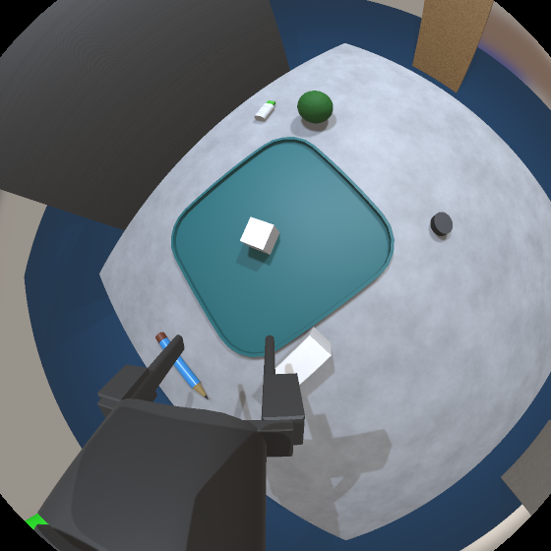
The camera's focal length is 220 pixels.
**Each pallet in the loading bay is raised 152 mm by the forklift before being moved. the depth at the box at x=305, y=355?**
206 mm

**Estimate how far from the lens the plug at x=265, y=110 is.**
305 mm

